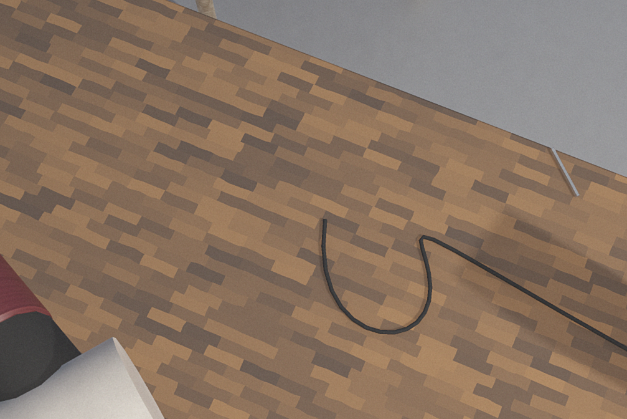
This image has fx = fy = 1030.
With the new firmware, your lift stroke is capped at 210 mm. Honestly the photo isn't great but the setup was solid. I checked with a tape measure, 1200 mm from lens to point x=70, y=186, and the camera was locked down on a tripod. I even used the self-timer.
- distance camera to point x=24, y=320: 746 mm.
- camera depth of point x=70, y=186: 1200 mm.
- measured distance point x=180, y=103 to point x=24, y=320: 532 mm.
